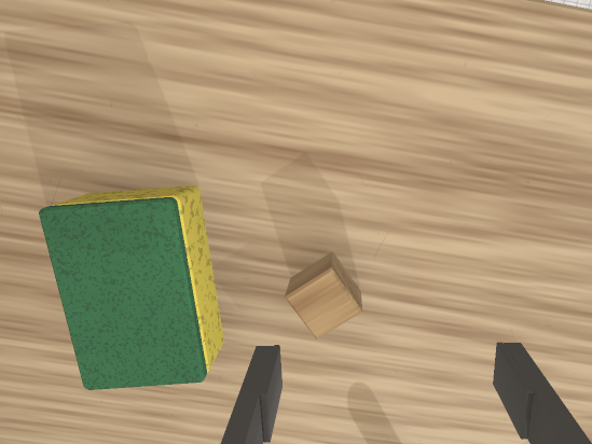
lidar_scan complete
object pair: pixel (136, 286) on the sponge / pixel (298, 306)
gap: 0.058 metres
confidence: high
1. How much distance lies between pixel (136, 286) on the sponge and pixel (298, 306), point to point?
0.058 metres
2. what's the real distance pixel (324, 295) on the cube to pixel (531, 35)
Approximately 0.125 metres
